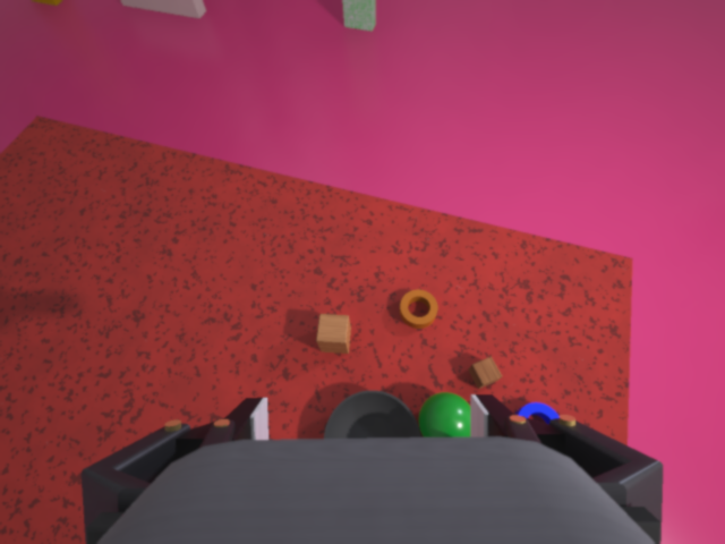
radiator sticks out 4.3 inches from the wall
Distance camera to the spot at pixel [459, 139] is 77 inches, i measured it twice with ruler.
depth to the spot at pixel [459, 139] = 77 inches
